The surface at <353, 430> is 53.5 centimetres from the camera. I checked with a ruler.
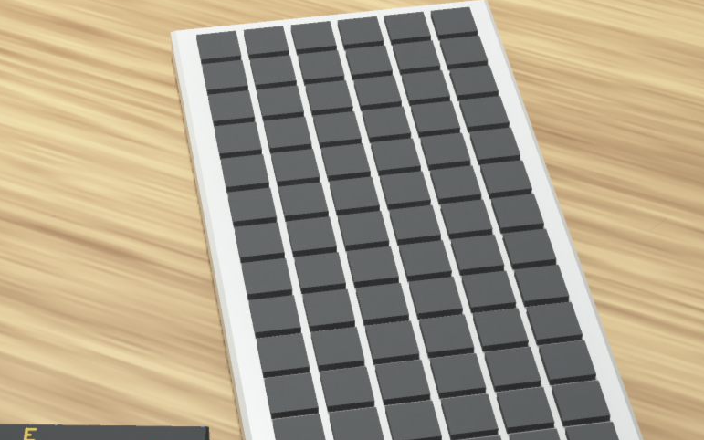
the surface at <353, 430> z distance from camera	53.5 centimetres
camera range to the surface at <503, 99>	62.9 centimetres
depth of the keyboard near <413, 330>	56 centimetres
